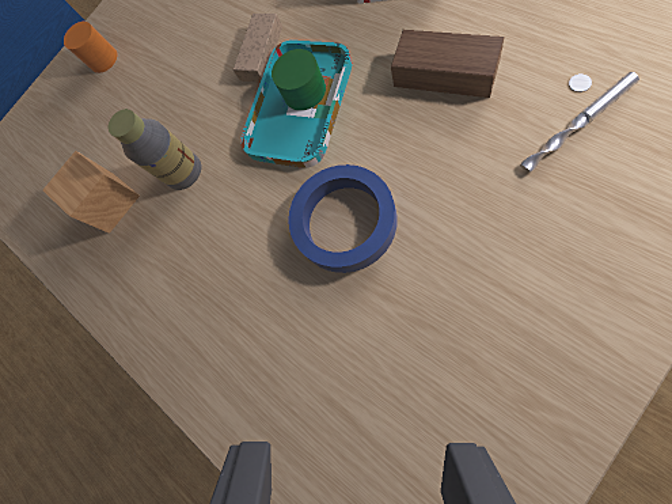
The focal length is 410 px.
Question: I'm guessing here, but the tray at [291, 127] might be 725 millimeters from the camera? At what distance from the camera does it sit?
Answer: approximately 464 millimeters

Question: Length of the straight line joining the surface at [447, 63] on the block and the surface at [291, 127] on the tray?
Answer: approximately 175 millimeters

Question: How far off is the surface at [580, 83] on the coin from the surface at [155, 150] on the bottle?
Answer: approximately 420 millimeters

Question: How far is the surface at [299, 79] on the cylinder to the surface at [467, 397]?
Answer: approximately 348 millimeters

